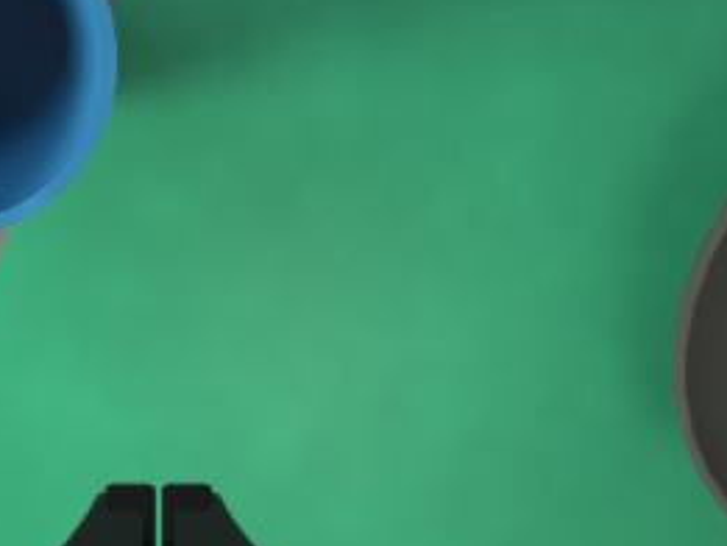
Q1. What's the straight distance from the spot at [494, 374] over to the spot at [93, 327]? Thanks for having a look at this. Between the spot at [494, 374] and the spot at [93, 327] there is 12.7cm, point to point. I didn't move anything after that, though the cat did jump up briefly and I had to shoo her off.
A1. 12.7cm.

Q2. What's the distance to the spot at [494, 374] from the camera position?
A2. 34.6cm.

